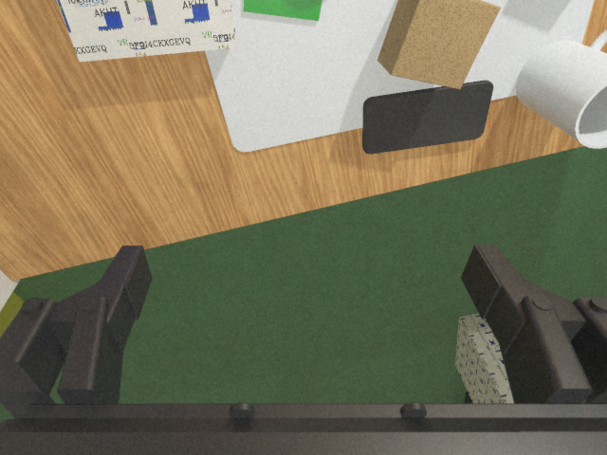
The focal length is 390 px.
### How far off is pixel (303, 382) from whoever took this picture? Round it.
2.27 meters.

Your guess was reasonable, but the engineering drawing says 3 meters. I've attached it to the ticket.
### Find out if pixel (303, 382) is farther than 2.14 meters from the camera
Yes.

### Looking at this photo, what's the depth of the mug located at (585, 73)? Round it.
0.52 meters.

